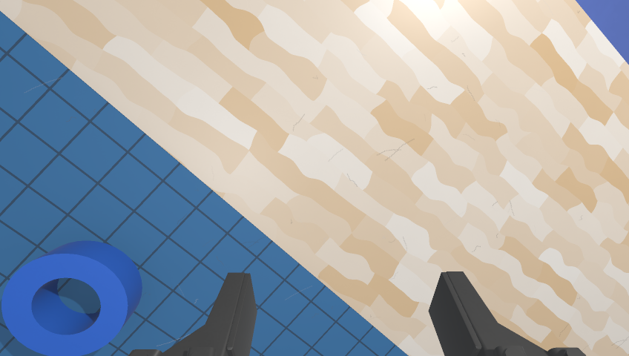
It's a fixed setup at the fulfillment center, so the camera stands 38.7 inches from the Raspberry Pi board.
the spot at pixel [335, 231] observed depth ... 7.6 inches
